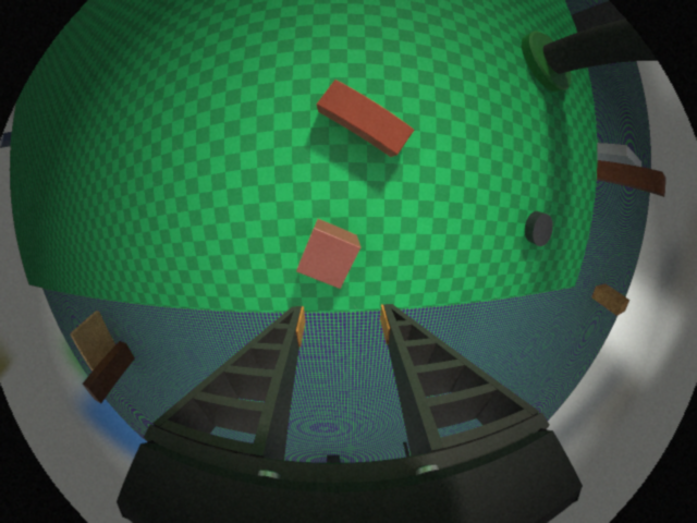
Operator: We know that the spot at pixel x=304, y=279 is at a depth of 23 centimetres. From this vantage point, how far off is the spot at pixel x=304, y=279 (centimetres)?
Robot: 23cm.
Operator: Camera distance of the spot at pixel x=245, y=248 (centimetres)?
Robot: Approximately 21.5cm.
